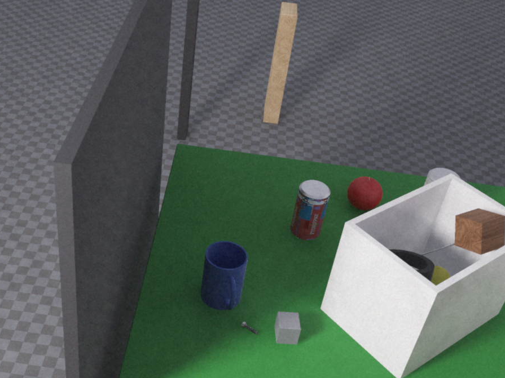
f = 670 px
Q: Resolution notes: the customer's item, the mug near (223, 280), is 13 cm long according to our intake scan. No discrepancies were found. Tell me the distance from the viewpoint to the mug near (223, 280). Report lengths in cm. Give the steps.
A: Actual size ≈ 13.0 cm (from the question)
Edge pixels: (219, 309), (228, 241)
Size in the image = √((228 − 219)² + (309 − 241)²) = 69 px
Depth = focal length × actual size ÷ size in the image = 670 × 13.0 ÷ 69 = 126.2 cm
